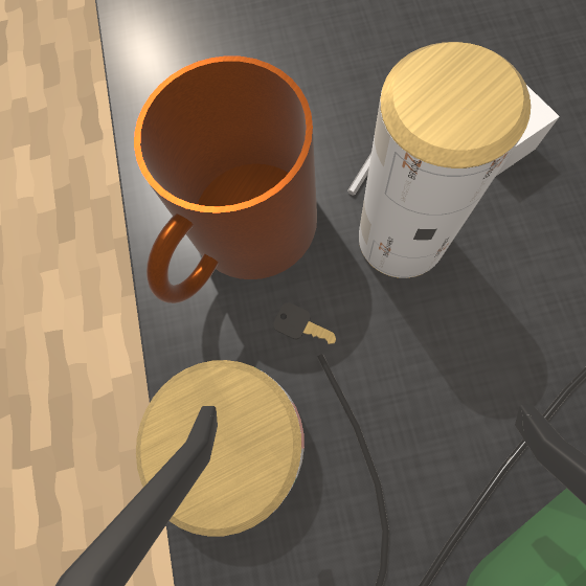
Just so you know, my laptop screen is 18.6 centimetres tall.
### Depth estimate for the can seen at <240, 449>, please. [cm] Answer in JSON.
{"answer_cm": 23.3}

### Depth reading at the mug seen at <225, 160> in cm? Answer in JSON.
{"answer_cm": 30.1}

